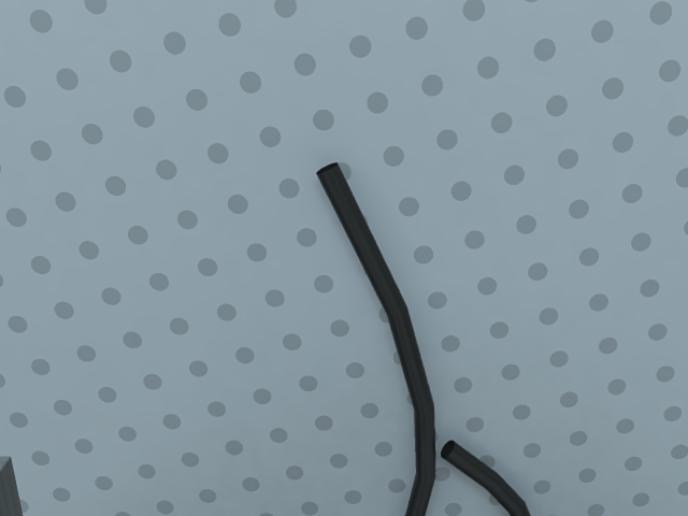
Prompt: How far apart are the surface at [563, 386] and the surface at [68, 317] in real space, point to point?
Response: 0.141 m.

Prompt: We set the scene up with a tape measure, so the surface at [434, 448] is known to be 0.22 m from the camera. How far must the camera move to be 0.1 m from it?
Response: 0.12 m.

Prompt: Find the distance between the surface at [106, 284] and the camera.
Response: 0.207 m.

